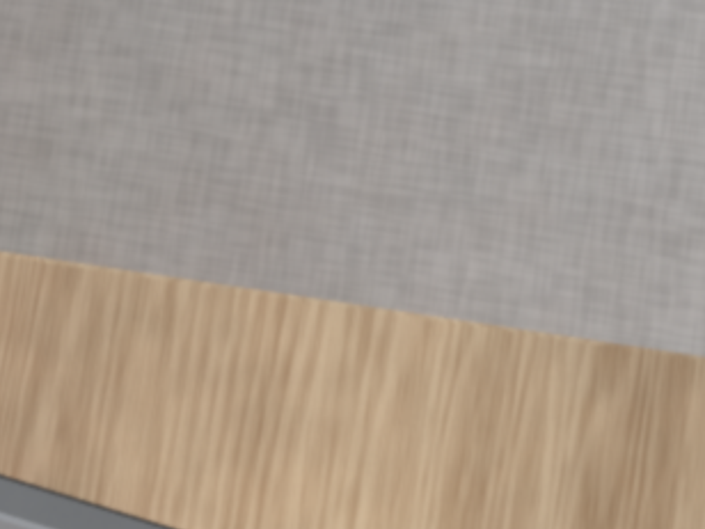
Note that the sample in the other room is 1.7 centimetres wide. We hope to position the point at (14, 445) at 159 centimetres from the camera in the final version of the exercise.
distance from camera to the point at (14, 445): 115 centimetres.
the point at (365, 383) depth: 116 centimetres.
